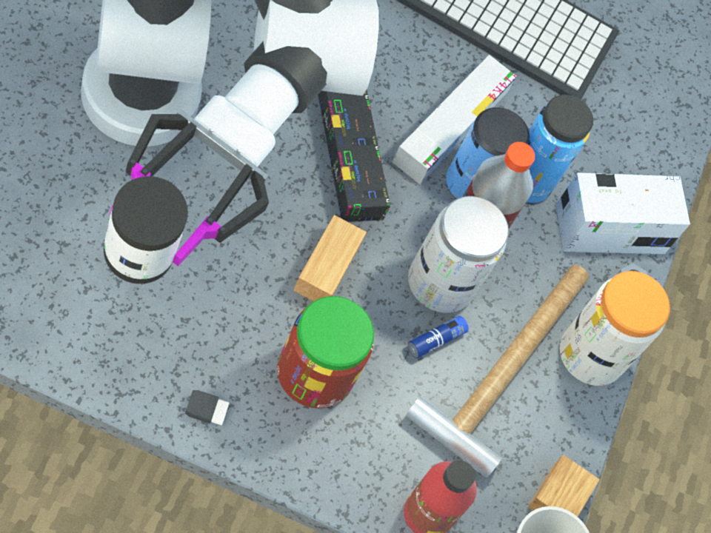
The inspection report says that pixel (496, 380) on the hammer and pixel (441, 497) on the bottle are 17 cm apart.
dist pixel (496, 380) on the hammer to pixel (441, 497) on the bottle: 17 cm
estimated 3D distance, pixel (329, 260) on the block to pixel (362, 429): 16 cm
